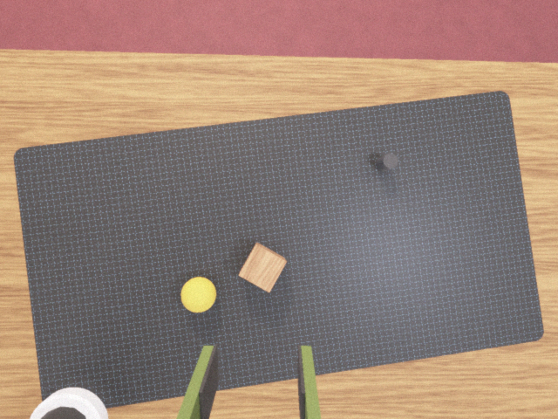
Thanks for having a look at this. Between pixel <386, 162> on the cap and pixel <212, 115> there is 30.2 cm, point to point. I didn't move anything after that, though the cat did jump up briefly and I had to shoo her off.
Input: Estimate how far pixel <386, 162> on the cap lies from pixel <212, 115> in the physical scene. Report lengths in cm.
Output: 30.2 cm
